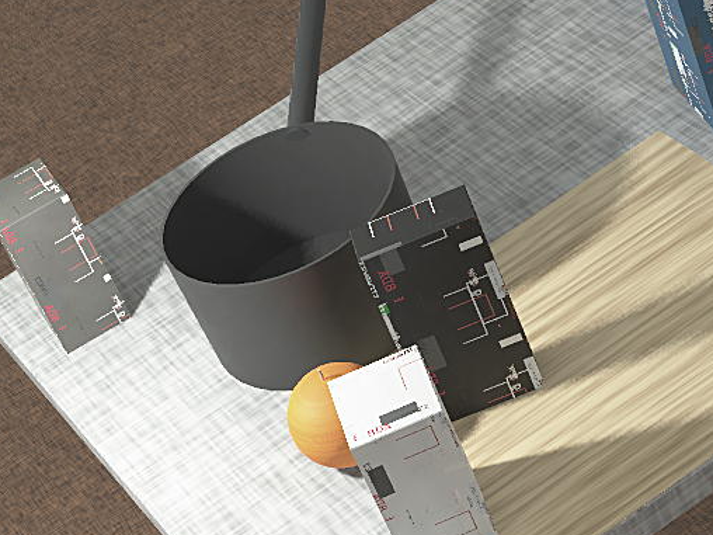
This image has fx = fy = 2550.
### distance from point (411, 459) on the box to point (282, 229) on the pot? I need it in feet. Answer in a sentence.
A straight line from point (411, 459) on the box to point (282, 229) on the pot would be 1.4 ft long.

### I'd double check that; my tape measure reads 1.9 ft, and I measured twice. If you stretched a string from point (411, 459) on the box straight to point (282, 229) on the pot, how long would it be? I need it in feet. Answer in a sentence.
Going straight from point (411, 459) on the box to point (282, 229) on the pot covers 1.9 ft.

